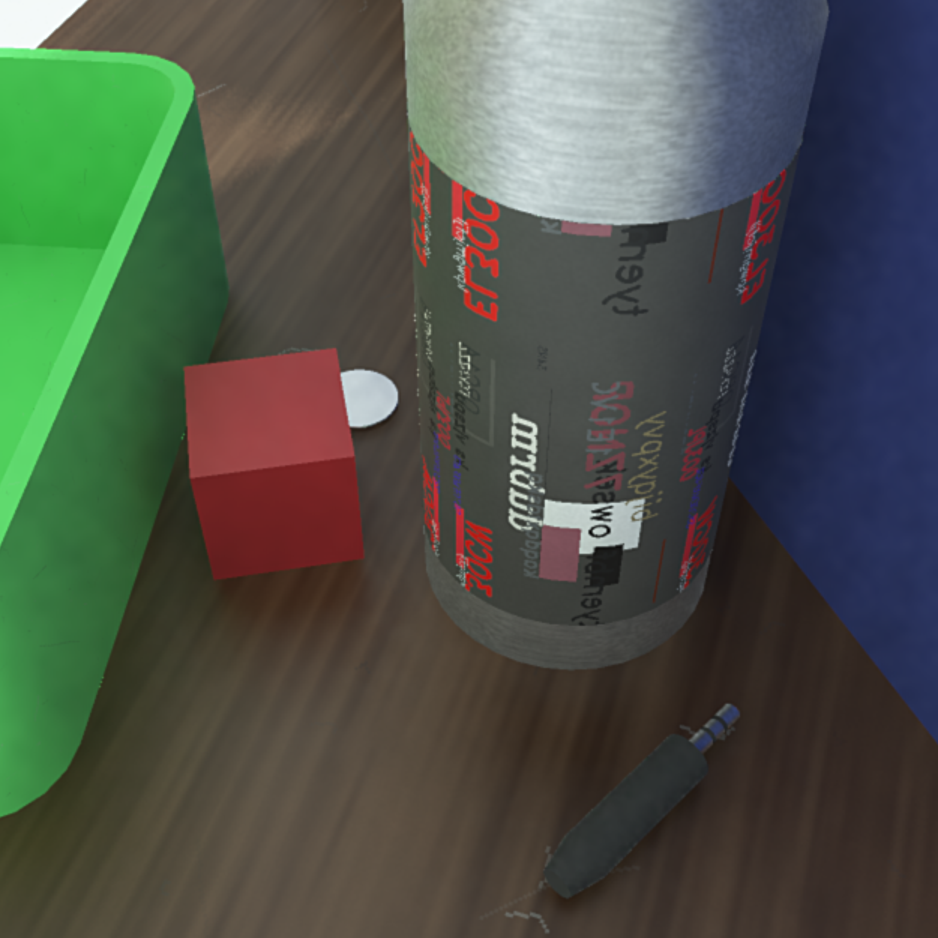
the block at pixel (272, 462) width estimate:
1.2 inches
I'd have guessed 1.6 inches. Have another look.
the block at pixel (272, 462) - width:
1.2 inches
